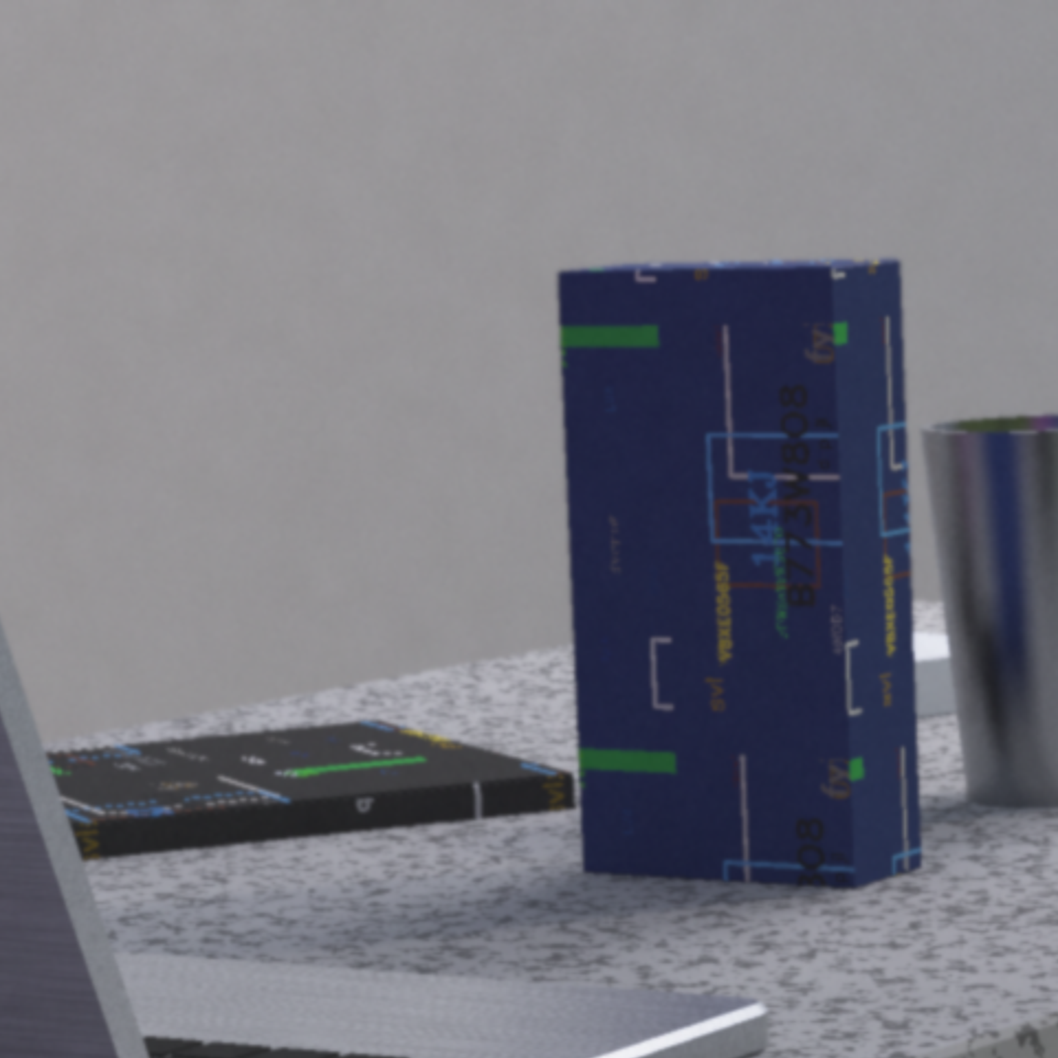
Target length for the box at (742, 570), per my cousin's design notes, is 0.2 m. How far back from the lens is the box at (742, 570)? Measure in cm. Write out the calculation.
True size ≈ 17.2 cm
Edge pixels: (728, 263), (750, 883)
Apparent size = √((750 − 728)² + (883 − 263)²) = 620 px
Focal length ≈ 5200 px
Distance from the camera = focal length × true size ÷ apparent size = 5200 × 17.2 ÷ 620 = 144.3 cm
